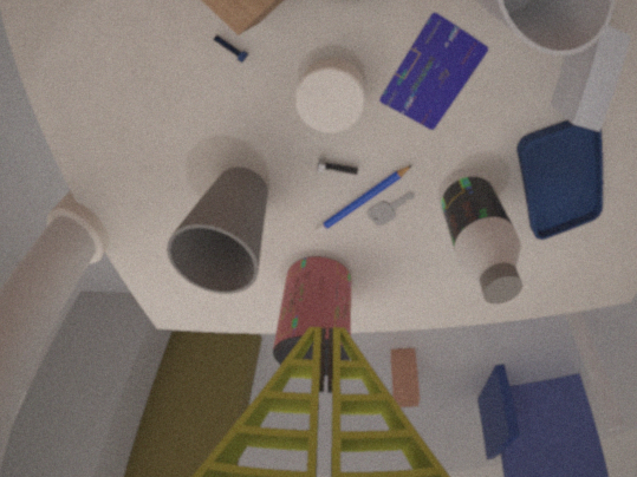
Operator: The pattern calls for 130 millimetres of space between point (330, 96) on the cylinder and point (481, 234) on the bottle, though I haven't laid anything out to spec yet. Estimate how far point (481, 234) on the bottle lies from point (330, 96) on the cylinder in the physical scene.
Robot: ~146 millimetres.
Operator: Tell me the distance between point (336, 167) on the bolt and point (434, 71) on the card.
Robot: ~116 millimetres.
